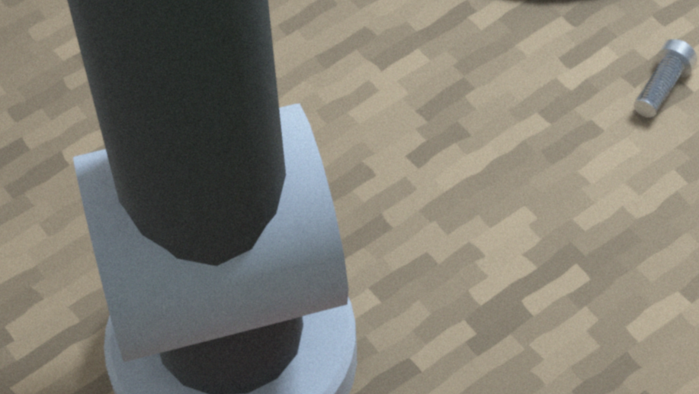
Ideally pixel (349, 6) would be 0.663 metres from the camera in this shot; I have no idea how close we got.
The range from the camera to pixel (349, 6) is 1.135 metres.
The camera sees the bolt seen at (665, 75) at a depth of 1.065 metres.
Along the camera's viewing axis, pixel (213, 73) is 0.694 metres out.
